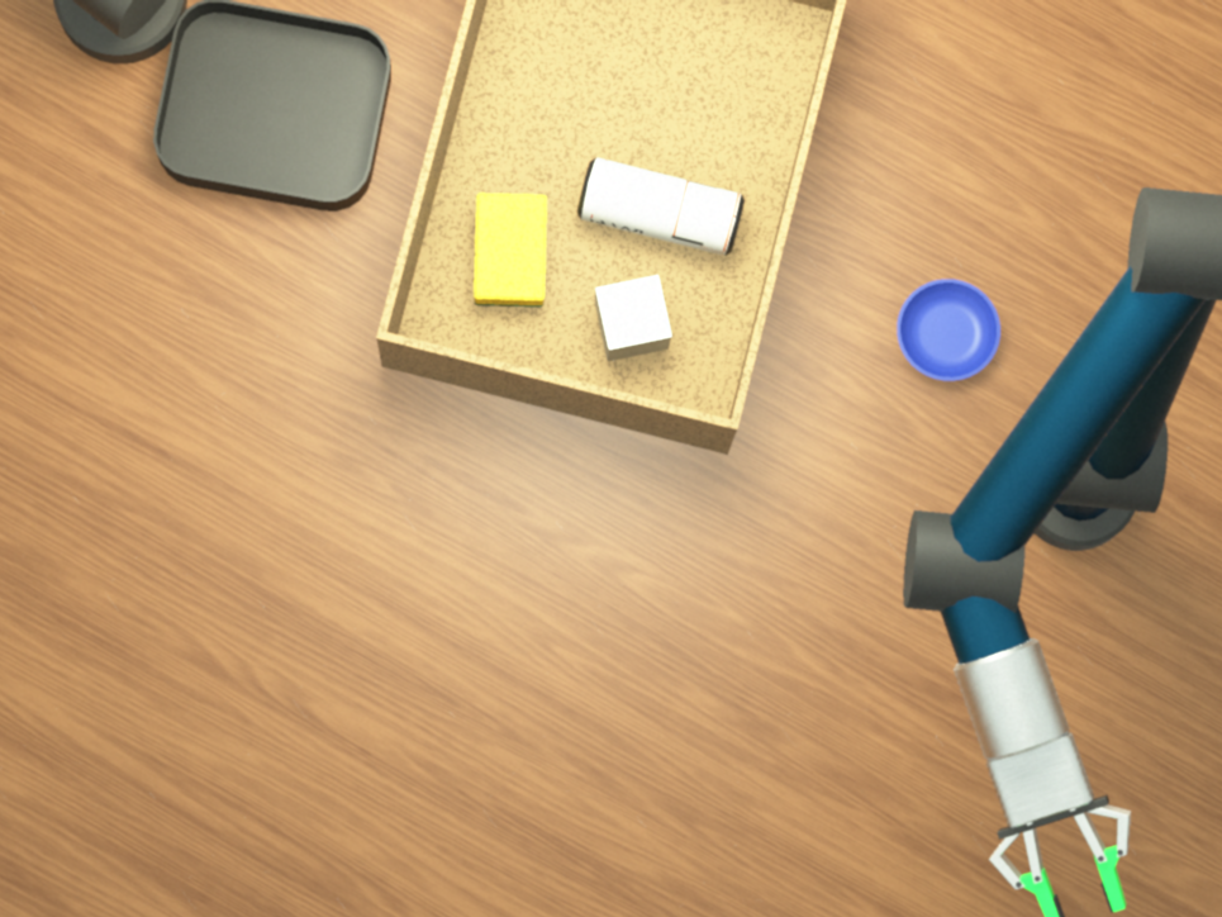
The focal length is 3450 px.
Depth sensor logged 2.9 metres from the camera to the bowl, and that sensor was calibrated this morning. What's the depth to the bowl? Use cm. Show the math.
Depth ≈ 290.0 cm (from the question)
There's nothing to calculate: the depth is 290.0 cm.
